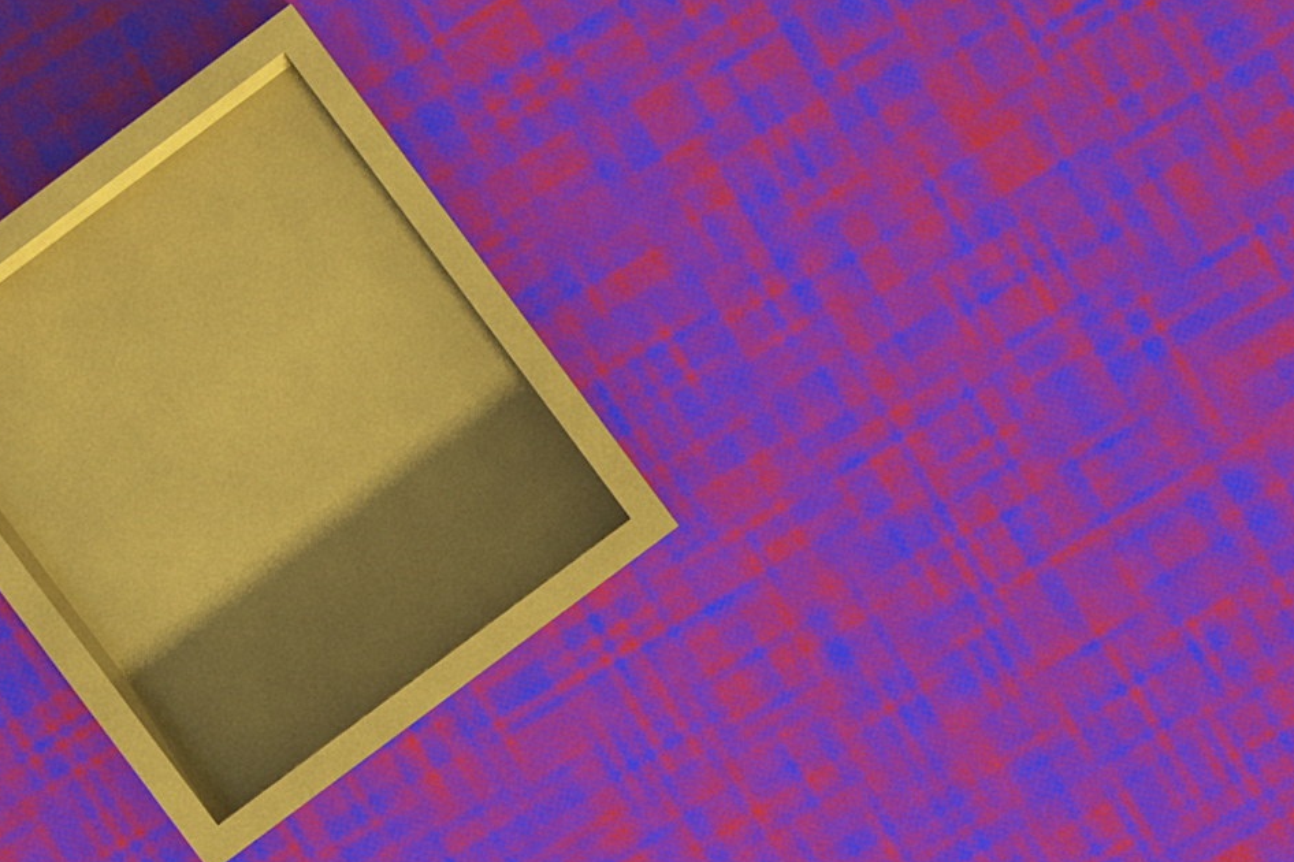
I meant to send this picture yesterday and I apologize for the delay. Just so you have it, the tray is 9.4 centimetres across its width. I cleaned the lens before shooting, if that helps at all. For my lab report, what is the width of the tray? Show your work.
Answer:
Actual size = 9.4 cm (as stated)
So the width is 9.4 cm.
